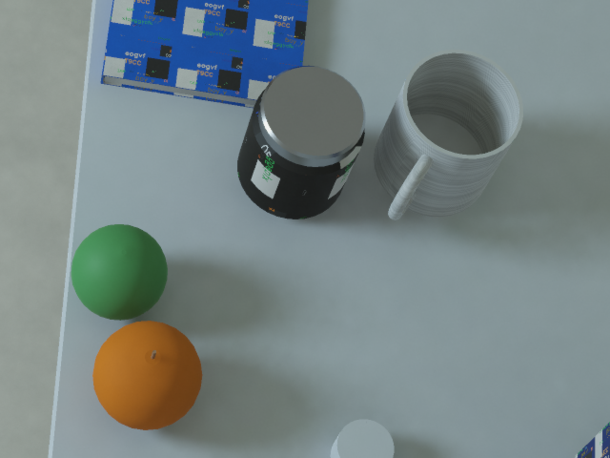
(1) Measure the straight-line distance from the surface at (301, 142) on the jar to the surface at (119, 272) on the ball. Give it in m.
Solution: ~0.155 metres
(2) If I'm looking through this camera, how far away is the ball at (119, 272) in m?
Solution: ~1.208 metres
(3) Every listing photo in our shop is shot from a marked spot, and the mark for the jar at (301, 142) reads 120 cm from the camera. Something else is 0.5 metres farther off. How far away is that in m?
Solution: 1.7 metres
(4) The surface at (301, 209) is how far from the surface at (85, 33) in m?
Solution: ~0.945 metres
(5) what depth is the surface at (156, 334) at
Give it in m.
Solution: ~1.157 metres
